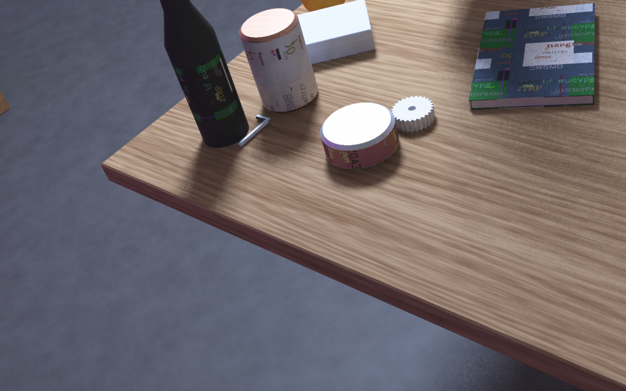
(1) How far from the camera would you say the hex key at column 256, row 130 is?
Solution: 95.3cm
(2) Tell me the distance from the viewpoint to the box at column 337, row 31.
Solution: 103.7cm
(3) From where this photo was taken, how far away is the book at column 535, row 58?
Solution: 91.1cm
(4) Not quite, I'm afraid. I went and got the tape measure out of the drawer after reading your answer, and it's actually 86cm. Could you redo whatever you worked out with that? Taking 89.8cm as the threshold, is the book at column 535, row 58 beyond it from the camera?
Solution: No
